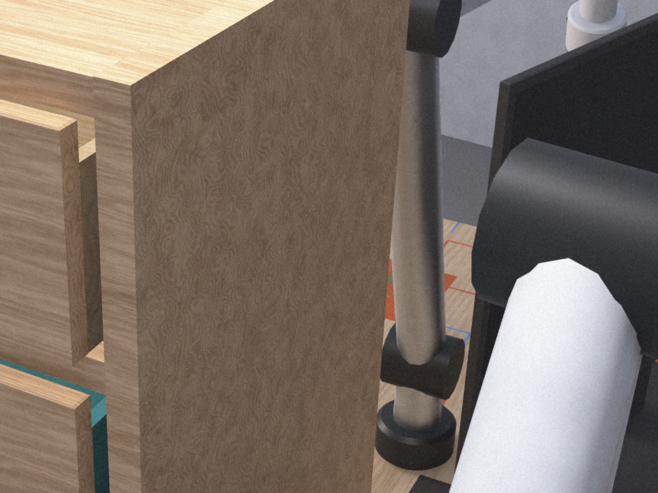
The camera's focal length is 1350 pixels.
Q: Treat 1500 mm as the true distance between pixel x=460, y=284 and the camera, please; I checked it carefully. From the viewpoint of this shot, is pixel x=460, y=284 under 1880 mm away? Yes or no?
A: yes
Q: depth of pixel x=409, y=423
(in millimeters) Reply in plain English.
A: Depth: 1199 mm.
